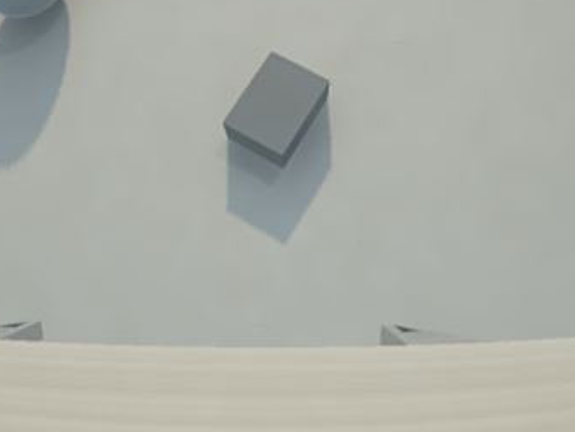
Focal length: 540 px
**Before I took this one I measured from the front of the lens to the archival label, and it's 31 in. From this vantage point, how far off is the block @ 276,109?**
9.3 in

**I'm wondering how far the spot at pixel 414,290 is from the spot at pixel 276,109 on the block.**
4 in

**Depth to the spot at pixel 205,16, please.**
10.6 in

